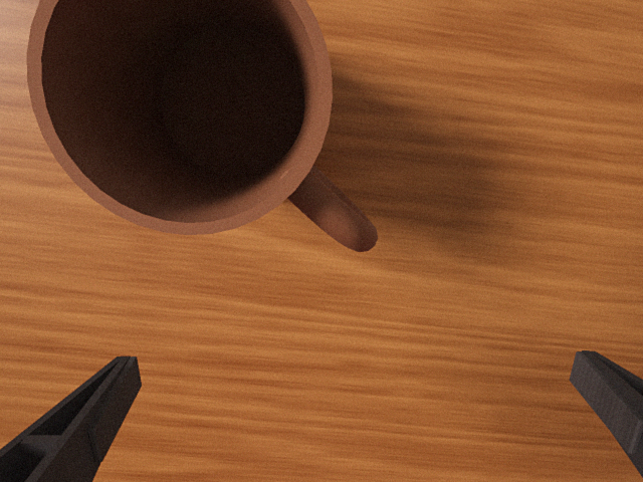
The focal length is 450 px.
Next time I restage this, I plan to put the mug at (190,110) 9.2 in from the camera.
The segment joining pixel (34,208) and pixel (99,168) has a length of 4.5 in.
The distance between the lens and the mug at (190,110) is 7.5 in.
